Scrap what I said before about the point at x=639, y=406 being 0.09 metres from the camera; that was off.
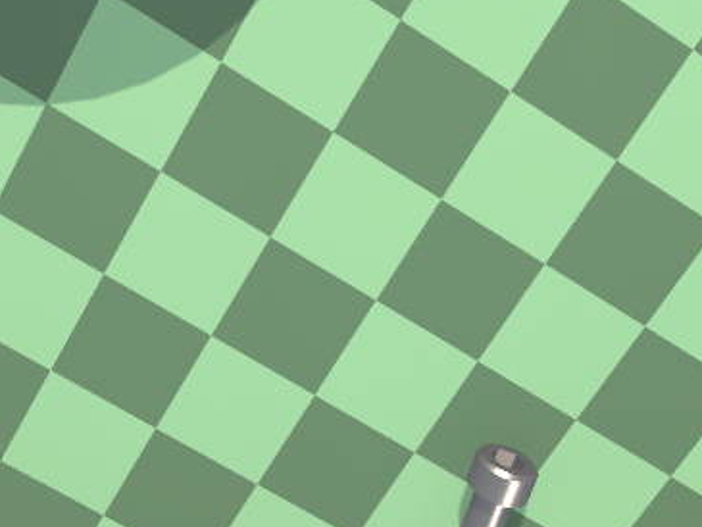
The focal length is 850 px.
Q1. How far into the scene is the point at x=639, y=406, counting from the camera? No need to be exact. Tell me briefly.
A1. Around 0.1 metres.

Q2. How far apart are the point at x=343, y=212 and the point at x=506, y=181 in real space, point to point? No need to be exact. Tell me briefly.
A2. approx 0.02 metres

